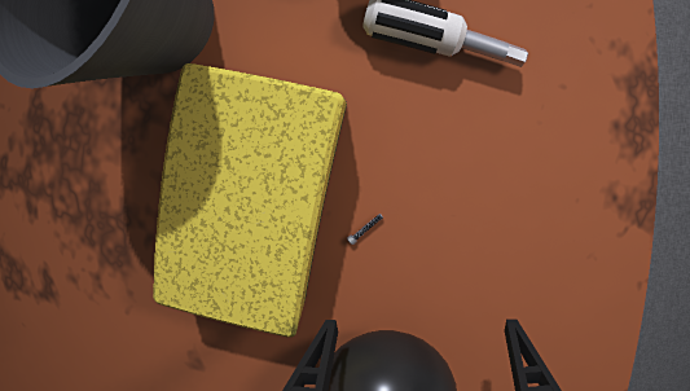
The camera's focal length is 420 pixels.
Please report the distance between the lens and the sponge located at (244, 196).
16.1 centimetres
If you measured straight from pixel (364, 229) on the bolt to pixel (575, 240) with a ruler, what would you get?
11.3 centimetres
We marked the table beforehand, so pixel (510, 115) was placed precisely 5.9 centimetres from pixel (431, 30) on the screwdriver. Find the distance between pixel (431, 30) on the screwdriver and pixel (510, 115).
5.9 centimetres
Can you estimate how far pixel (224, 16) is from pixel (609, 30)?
19.4 centimetres
